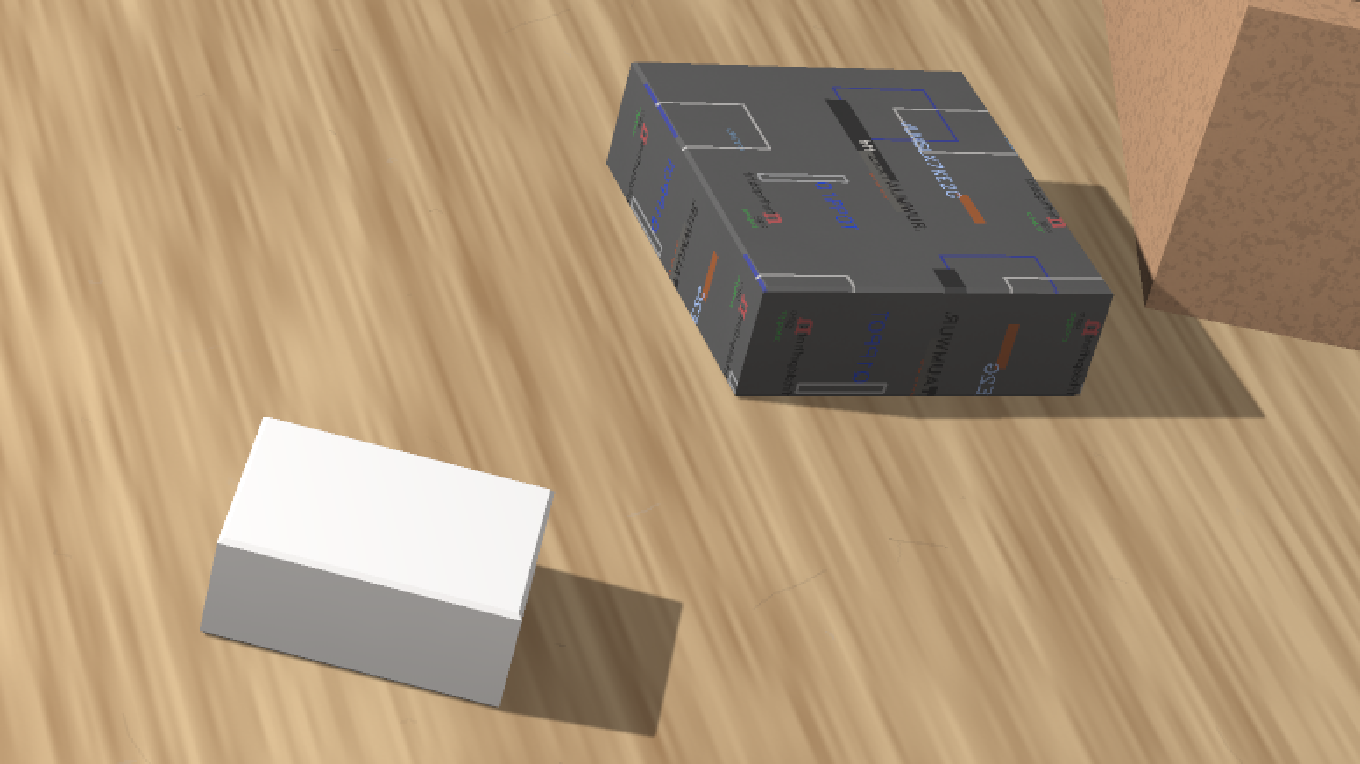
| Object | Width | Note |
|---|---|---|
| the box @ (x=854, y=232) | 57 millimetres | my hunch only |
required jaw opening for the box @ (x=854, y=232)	90 millimetres.
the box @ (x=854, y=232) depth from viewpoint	890 millimetres.
